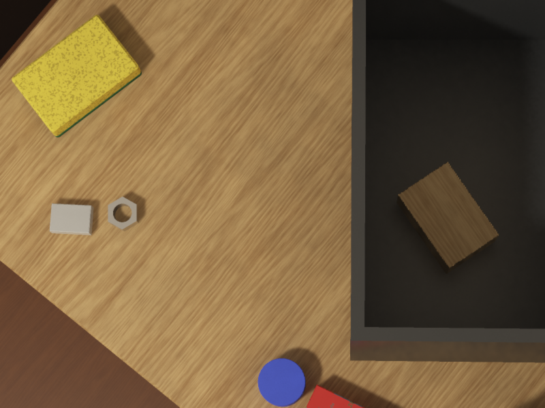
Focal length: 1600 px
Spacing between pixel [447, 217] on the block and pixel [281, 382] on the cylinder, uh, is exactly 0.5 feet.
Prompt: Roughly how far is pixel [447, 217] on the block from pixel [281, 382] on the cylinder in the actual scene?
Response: 0.5 feet.

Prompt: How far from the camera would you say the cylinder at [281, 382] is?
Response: ~3.4 feet.

